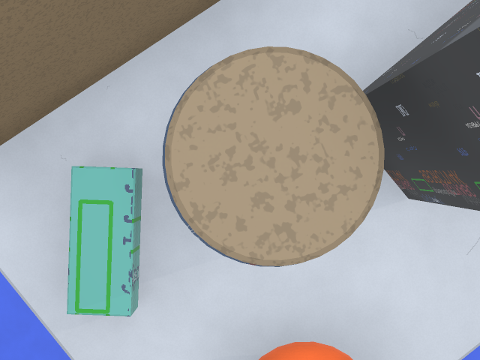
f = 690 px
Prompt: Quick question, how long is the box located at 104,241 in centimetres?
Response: 7cm.

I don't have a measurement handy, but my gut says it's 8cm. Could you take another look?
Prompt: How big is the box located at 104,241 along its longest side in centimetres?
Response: 7cm.

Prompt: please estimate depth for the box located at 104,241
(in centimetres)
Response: 32cm.

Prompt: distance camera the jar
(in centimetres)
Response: 20cm.

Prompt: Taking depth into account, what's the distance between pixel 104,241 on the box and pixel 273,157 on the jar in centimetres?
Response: 15cm.

